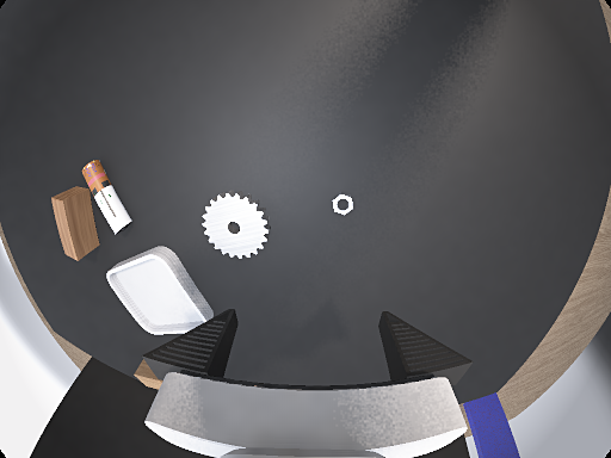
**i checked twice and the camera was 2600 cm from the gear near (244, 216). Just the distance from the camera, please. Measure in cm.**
Roughly 16 cm. The 2600 cm figure must have the wrong number or unit.

